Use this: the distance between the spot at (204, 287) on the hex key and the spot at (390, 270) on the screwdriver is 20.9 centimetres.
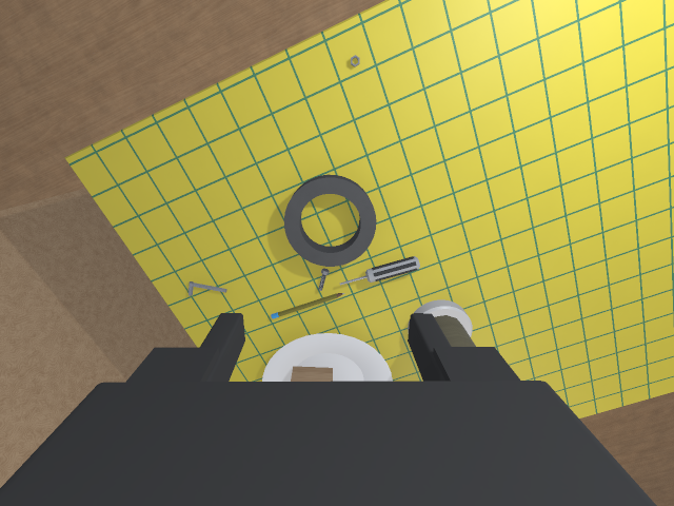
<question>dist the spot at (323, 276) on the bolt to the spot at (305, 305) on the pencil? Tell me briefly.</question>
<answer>Straight line: 4.3 centimetres.</answer>
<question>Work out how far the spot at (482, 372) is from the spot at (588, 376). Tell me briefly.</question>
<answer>Straight line: 48.5 centimetres.</answer>
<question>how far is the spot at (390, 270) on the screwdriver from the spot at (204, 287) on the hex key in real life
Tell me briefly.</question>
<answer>Straight line: 20.9 centimetres.</answer>
